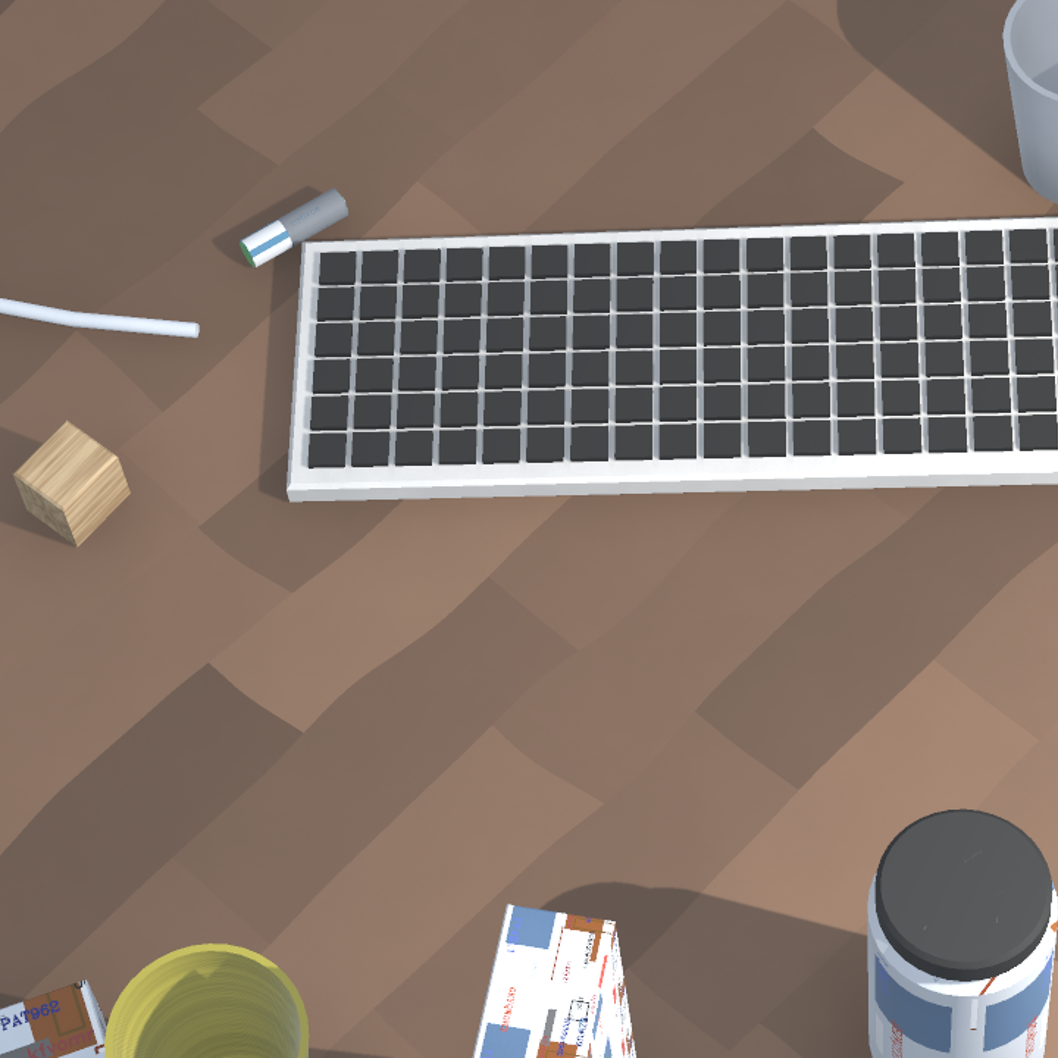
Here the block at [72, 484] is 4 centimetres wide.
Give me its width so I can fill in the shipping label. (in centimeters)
4
